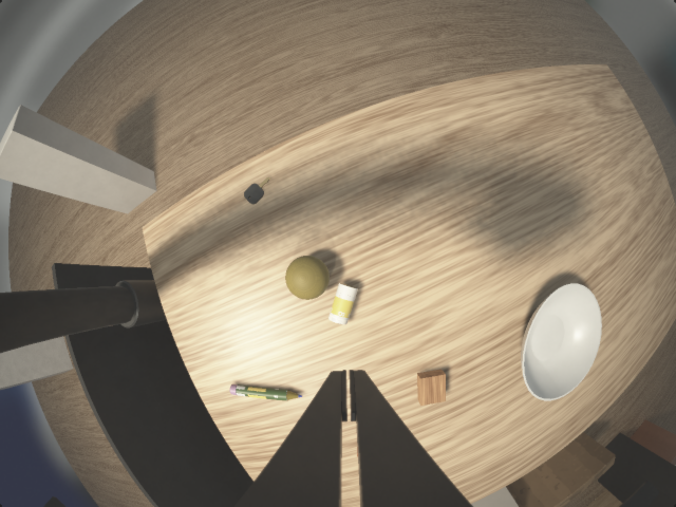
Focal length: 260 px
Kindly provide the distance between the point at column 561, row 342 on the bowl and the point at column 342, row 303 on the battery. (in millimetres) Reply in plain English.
Straight-line distance, the point at column 561, row 342 on the bowl to the point at column 342, row 303 on the battery: 384 mm.
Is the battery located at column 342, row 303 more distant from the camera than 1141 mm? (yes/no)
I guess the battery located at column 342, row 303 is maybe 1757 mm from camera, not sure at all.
No.
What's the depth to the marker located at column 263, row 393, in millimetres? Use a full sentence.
Along the camera's viewing axis, the marker located at column 263, row 393 is 338 mm out.
